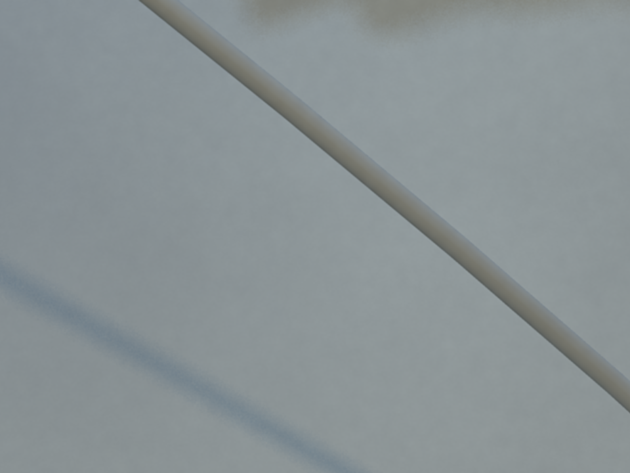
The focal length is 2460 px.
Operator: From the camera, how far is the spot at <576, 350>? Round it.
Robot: Approximately 16 inches
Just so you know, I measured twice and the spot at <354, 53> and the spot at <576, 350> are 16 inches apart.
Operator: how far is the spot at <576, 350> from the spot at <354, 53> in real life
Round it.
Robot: 16 inches
